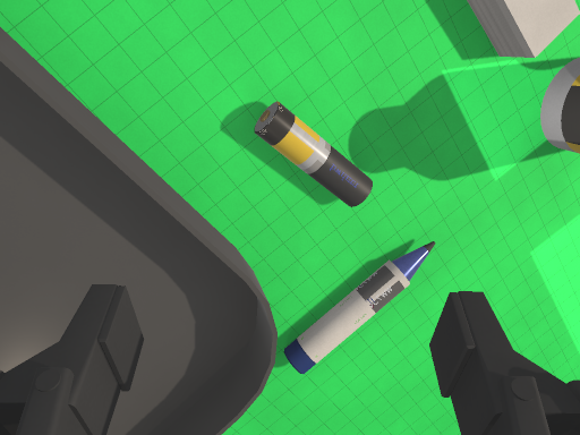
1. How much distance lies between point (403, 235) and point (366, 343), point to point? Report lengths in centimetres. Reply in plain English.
In the real scene, point (403, 235) and point (366, 343) are separated by 7.5 centimetres, point to point.
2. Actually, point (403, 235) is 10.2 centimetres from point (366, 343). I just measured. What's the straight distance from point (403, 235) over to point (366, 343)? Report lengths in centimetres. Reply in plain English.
The segment joining point (403, 235) and point (366, 343) has a length of 10.2 centimetres.
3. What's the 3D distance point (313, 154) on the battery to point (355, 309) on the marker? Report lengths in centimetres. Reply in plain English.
From point (313, 154) on the battery to point (355, 309) on the marker it is 13 centimetres.
